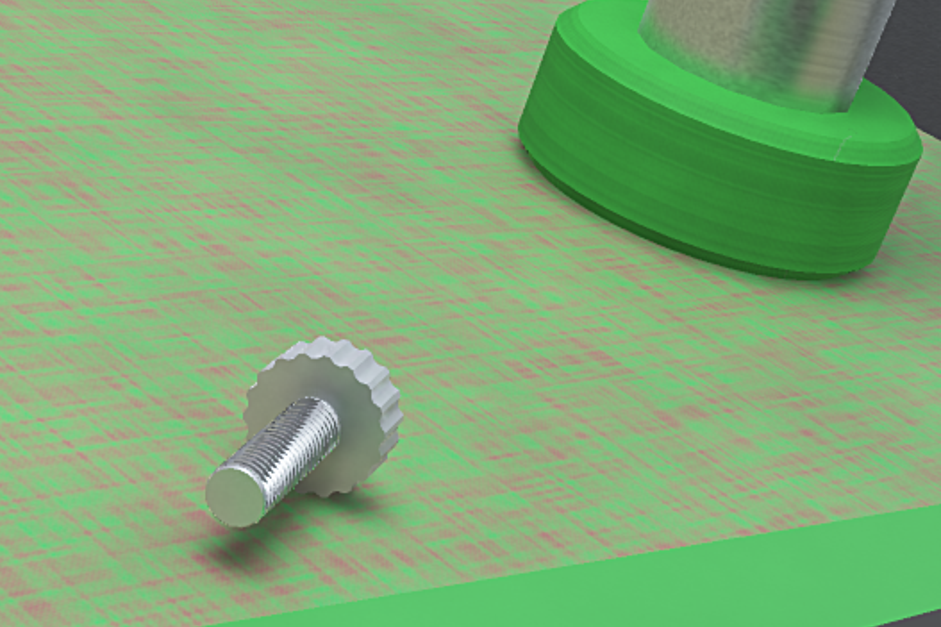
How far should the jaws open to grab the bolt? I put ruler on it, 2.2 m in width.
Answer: It looks closer to 2.2 cm, so I'd double-check that 2.2 m.
